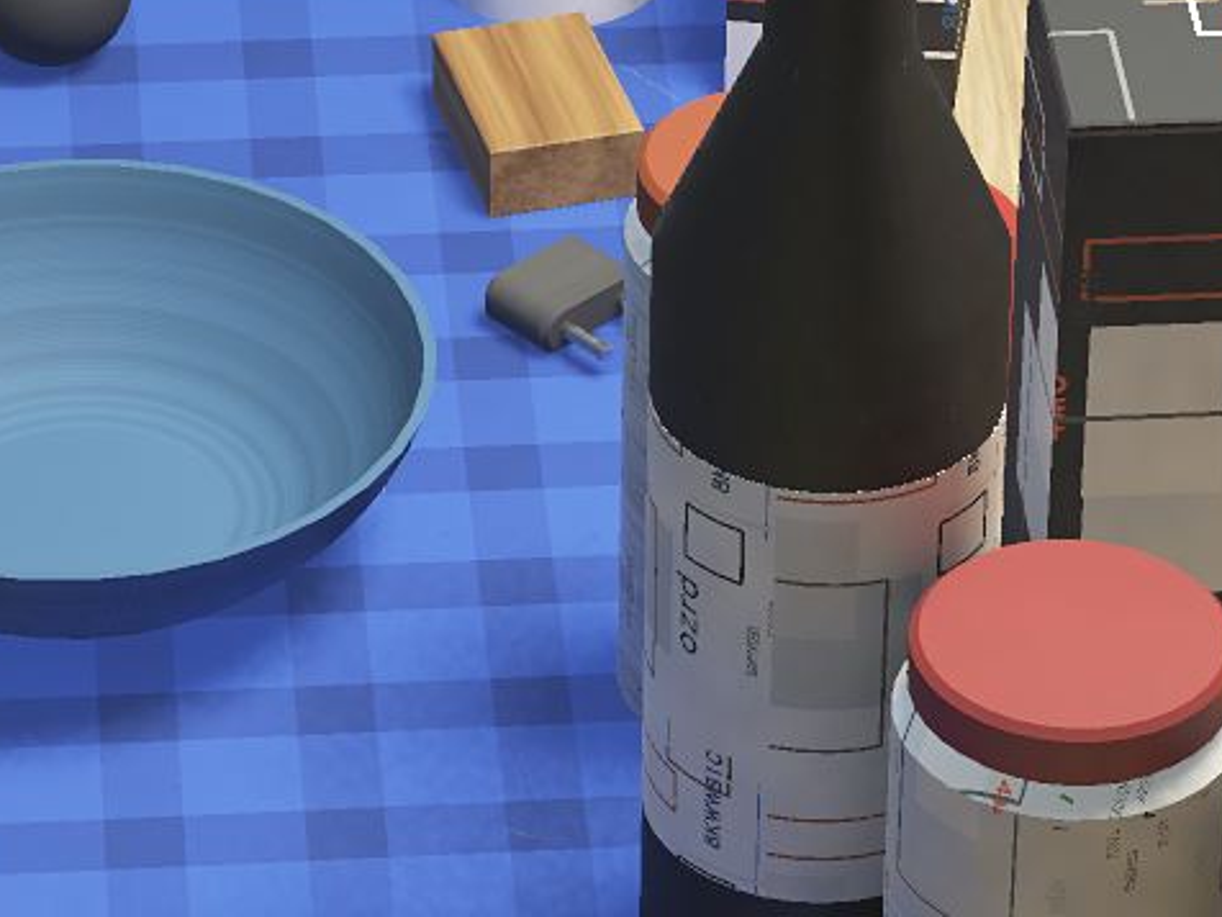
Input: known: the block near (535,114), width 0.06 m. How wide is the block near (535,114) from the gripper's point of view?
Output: 0.06 m
